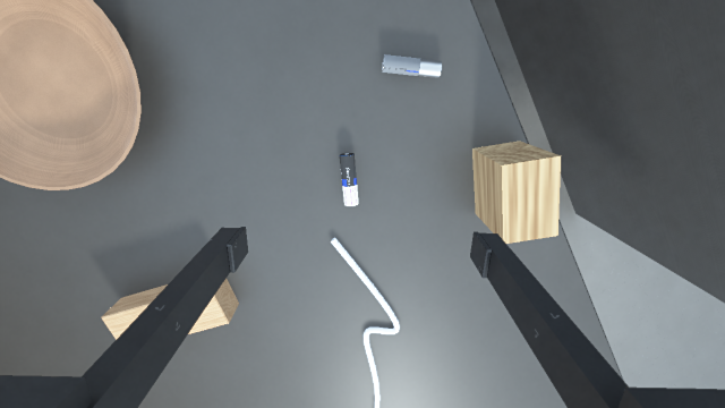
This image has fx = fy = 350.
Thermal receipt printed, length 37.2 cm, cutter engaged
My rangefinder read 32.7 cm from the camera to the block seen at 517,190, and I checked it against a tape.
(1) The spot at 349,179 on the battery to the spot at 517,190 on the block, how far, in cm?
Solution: 17.2
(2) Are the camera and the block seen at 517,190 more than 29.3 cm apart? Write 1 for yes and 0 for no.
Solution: 1
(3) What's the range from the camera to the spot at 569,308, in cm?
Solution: 47.6
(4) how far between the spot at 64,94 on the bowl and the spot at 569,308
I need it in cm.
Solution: 65.8
